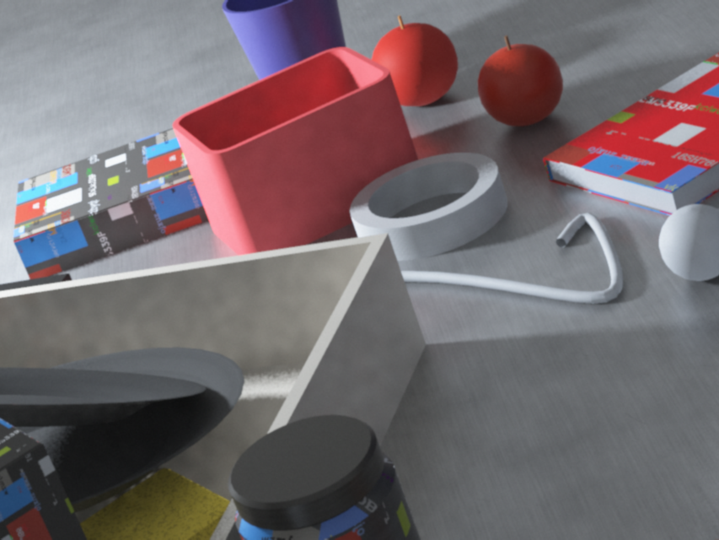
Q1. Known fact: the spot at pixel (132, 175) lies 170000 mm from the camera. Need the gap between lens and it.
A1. That 170000 mm doesn't fit this picture. I'd estimate 1362 mm.

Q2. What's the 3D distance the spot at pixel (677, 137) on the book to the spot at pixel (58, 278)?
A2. 426 mm

